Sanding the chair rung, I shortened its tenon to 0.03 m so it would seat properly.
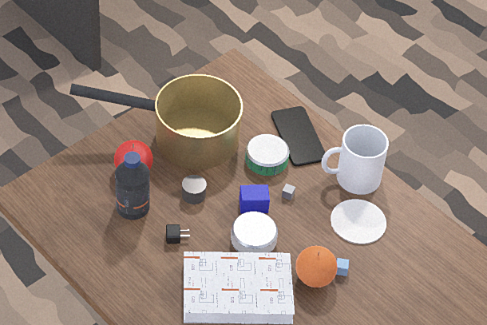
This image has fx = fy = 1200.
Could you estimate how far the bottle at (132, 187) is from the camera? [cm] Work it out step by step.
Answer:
Actual span ≈ 6.3 cm
Opposite edges: (115, 185), (149, 185)
Apparent span = 149 - 115 = 34 px
Depth = focal length · actual span / apparent span = 1200 · 6.3 / 34 = 222.4 cm
